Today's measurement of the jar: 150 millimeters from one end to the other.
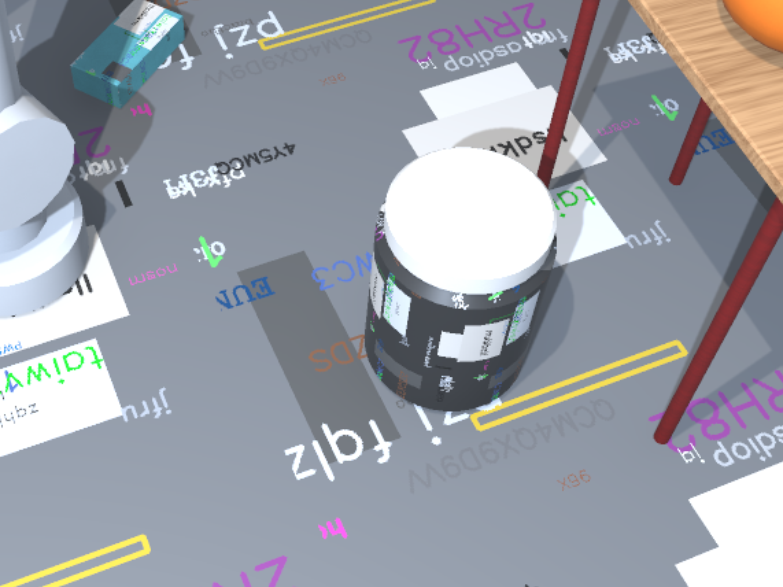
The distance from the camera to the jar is 592 millimeters.
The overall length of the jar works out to 150 millimeters.
